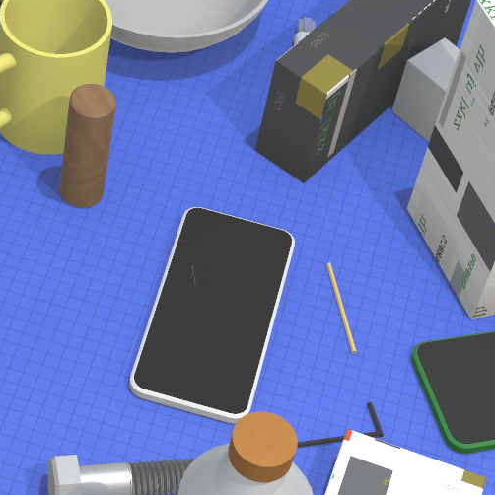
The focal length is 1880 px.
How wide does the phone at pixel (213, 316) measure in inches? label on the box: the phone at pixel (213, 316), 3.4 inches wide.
No need to estimate: it's 3.4 inches.
